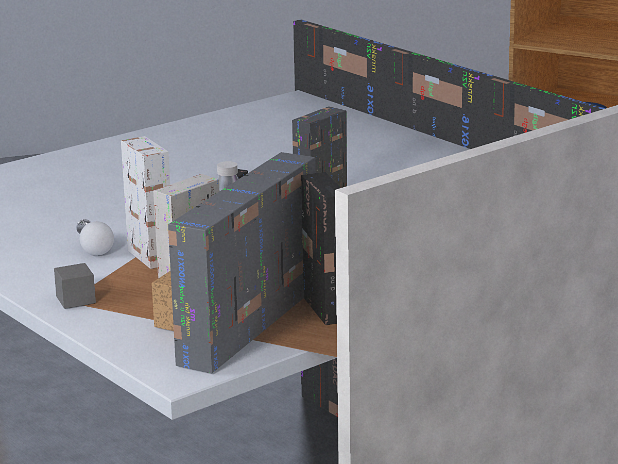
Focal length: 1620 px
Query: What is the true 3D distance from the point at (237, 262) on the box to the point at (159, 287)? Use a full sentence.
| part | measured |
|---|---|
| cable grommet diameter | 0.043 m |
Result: As the crow flies, the point at (237, 262) on the box to the point at (159, 287) is 0.15 m.
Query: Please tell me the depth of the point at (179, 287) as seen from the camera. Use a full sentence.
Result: The camera sees the point at (179, 287) at a depth of 2.08 m.
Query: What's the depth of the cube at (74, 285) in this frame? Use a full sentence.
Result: The distance from the camera to the cube at (74, 285) is 2.3 m.
